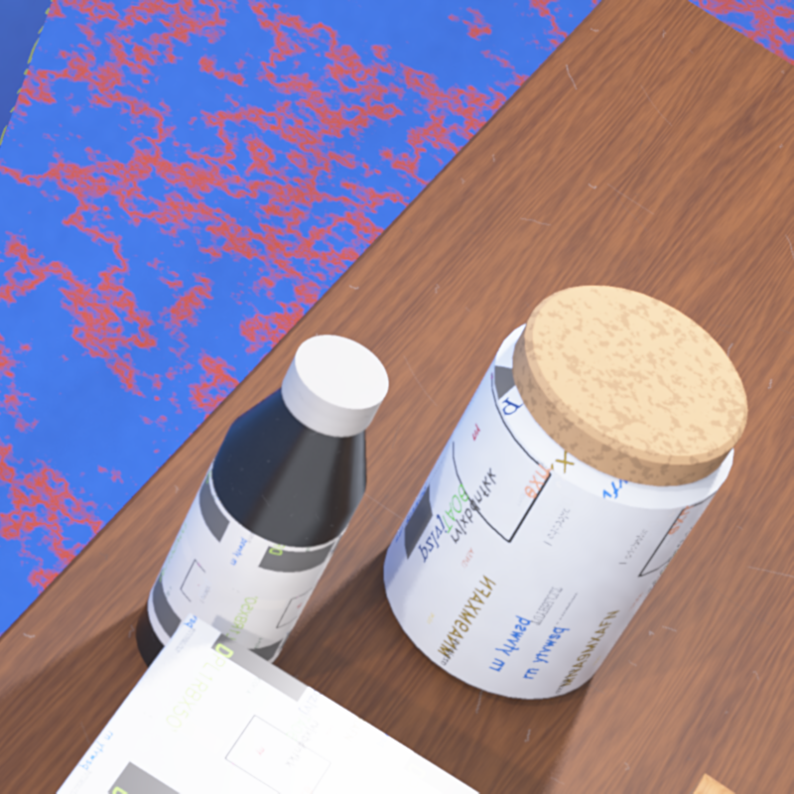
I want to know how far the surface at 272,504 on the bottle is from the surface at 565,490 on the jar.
Roughly 10.1 cm.
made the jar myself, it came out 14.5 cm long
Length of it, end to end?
According to the information above, 14.5 cm.
